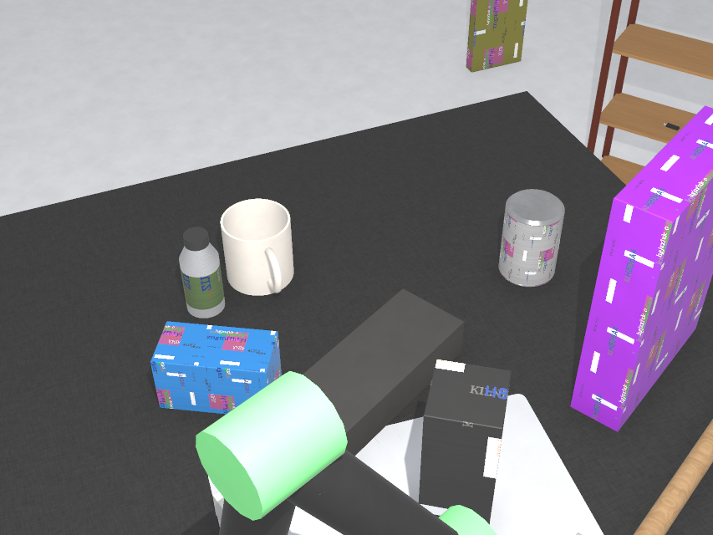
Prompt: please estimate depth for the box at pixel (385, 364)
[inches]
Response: 43.3 in

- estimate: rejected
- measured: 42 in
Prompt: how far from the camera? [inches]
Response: 42 in

